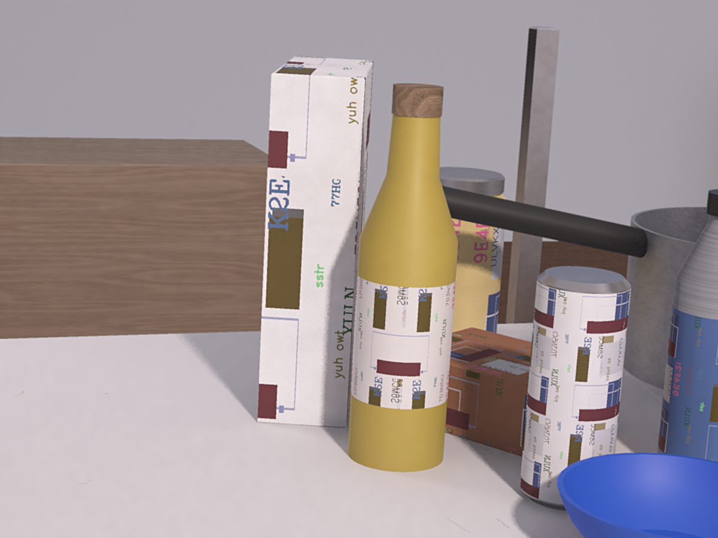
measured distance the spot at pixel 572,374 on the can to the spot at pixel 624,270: 478.4 cm
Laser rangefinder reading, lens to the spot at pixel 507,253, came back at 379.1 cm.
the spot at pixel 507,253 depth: 379.1 cm
